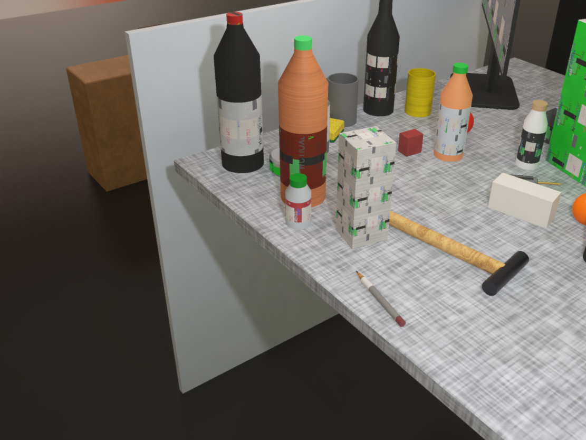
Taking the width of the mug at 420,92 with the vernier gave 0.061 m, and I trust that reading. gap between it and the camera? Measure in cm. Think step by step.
Physical size = 6.1 cm (from the question)
Edge pixels: (406, 91), (433, 93)
Apparent size = sqrt((433 - 406)^2 + (93 - 91)^2) = 27 px
Focal length ≈ 650 px
Distance from the camera = focal length * physical size / apparent size = 650 * 6.1 / 27 = 146.9 cm
